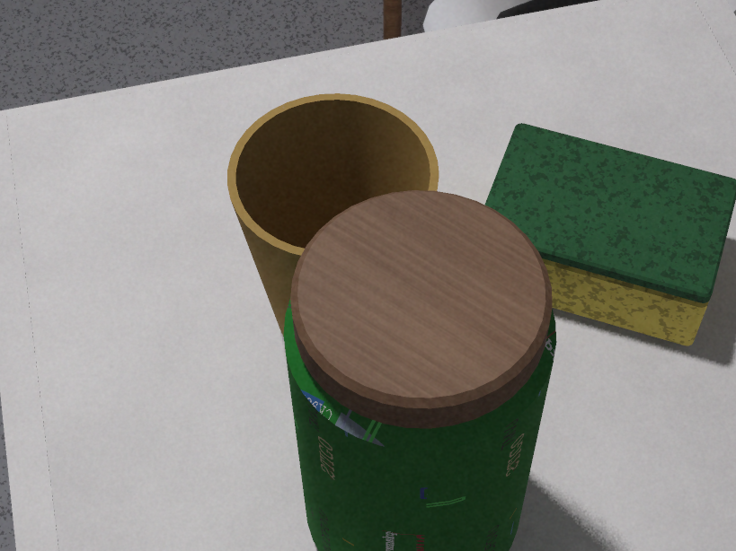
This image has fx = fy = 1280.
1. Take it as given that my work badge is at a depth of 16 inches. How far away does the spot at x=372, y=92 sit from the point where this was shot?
22.7 inches
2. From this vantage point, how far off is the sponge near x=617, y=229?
19.1 inches
